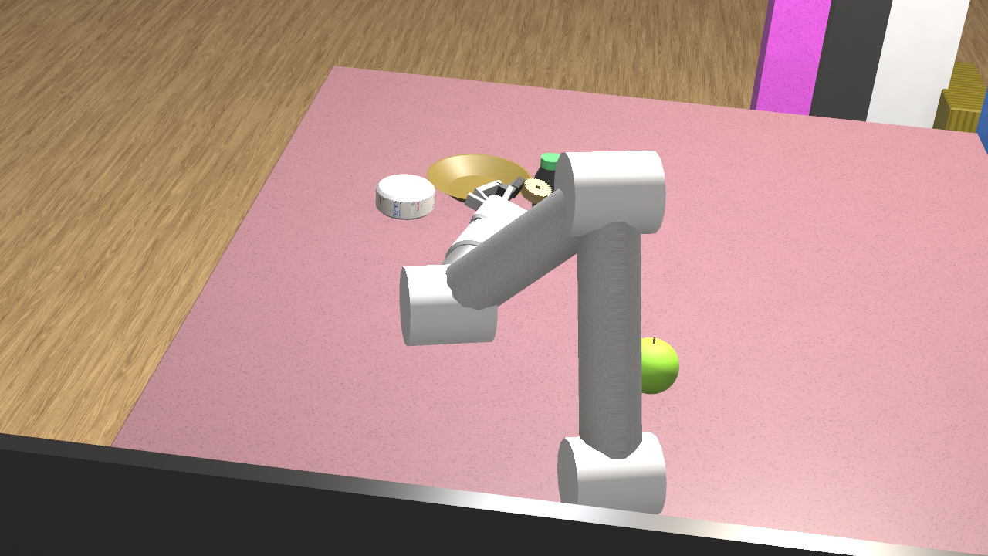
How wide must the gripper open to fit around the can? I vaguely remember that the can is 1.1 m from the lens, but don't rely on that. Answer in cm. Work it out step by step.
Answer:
Depth ≈ 195.9 cm
Endpoints: (376, 197), (434, 197)
Size in pixels = 434 - 376 = 58 px
Focal length ≈ 1370 px
Actual size = depth * size in pixels / focal length = 195.9 * 58 / 1370 = 8.3 cm
